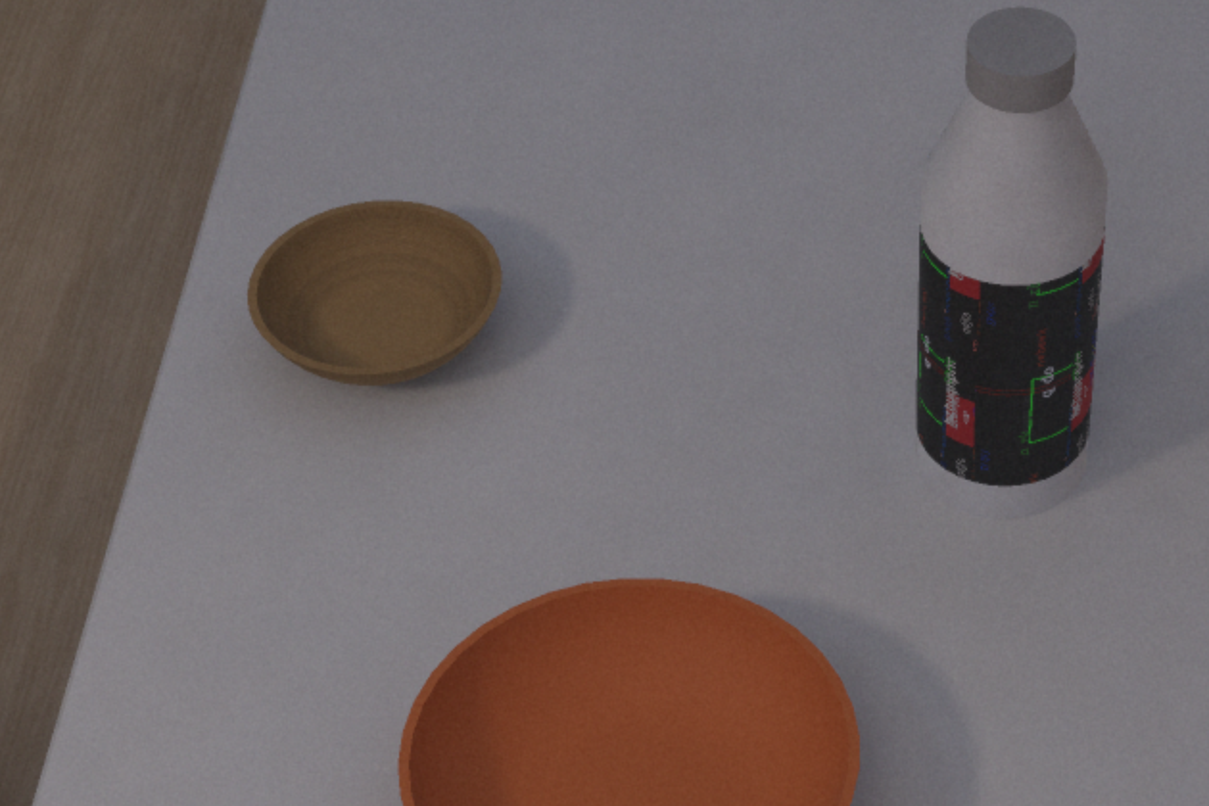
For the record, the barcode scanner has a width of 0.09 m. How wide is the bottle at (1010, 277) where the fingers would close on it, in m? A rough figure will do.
Approximately 0.05 m.
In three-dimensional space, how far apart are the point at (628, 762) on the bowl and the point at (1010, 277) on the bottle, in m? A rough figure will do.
Approximately 0.18 m.
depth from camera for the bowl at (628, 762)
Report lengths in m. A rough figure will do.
Approximately 0.89 m.
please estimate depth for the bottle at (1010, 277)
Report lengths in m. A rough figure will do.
Approximately 0.88 m.
